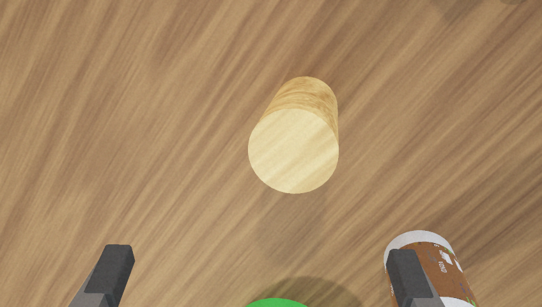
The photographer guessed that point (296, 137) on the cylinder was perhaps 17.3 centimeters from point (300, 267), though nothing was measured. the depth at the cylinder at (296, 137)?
Around 18.9 centimeters.
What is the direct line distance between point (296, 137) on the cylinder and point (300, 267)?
Around 16.7 centimeters.
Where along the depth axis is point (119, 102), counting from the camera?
Around 29.2 centimeters.
